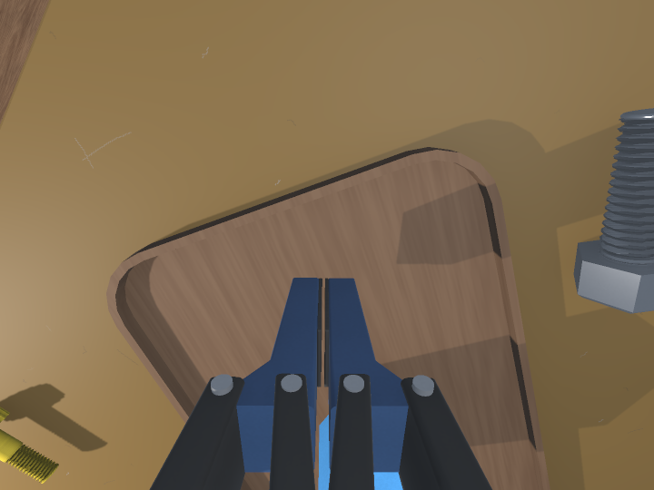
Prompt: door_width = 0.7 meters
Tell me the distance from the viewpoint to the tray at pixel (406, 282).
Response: around 0.148 meters

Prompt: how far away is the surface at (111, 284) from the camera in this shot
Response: around 0.139 meters

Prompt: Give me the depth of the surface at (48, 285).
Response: around 0.15 meters

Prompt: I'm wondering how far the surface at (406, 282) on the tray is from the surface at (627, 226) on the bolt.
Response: around 0.082 meters

